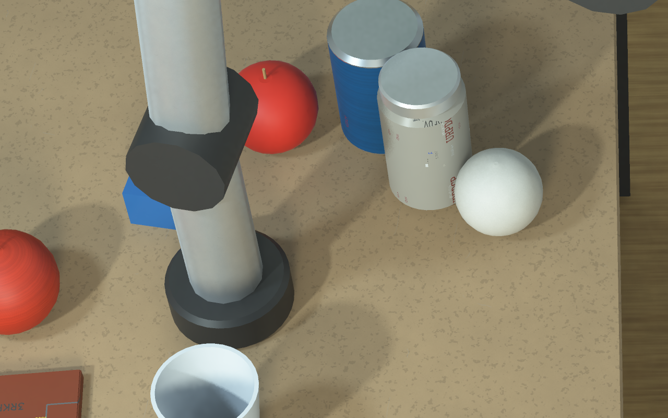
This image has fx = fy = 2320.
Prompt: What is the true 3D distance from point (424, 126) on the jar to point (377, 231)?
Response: Straight line: 0.11m.

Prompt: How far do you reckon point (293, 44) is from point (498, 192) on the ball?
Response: It comes to 0.28m.

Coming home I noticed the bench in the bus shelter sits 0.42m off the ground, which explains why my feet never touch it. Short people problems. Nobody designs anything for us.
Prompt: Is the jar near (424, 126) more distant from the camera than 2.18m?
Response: no

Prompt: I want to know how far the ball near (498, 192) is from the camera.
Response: Estimated at 1.72m.

